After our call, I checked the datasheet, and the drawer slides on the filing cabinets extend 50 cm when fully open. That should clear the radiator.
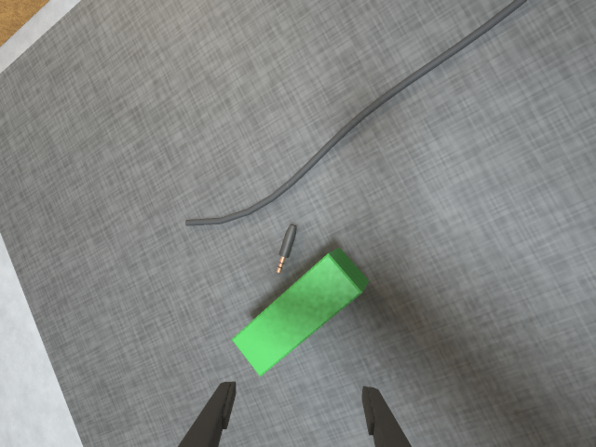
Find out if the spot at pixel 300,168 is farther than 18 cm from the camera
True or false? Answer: True.
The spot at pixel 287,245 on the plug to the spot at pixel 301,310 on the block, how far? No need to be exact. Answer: Approx. 6 cm.
